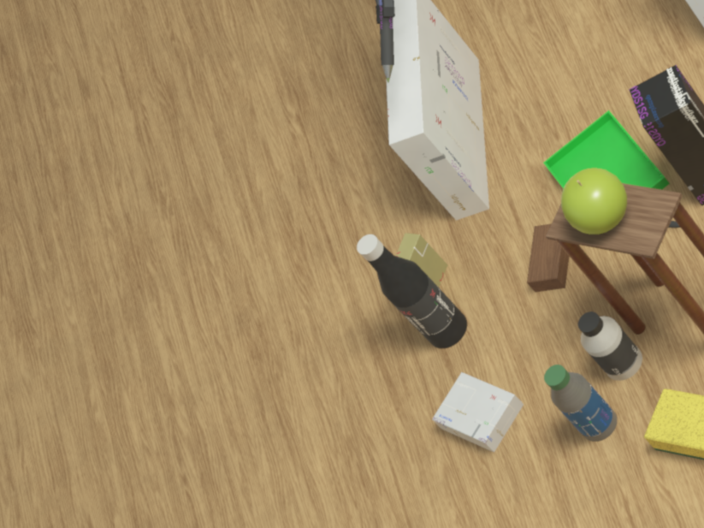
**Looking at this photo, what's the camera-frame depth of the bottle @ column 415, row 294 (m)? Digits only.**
3.48

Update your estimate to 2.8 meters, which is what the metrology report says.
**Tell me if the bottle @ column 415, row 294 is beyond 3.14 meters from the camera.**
no

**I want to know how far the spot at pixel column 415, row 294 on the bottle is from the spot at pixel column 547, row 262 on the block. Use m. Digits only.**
0.15

